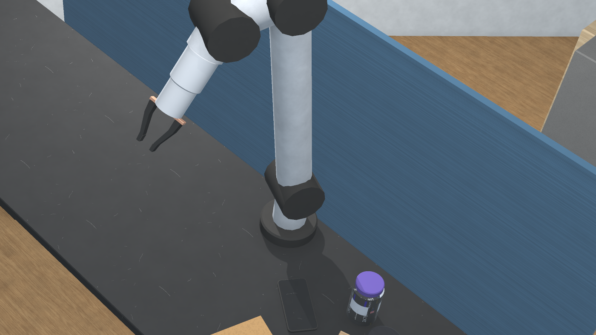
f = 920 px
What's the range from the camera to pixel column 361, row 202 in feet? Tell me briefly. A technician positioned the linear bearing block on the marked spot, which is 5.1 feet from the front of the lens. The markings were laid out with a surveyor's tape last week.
7.9 feet or so.
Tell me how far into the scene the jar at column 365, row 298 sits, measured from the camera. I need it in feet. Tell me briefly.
6.5 feet from the camera.
